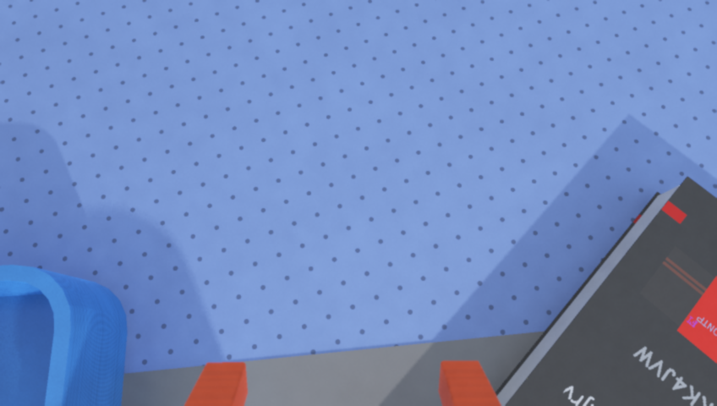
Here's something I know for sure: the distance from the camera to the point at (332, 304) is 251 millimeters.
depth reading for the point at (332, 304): 251 millimeters
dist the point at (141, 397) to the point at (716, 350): 279 millimeters
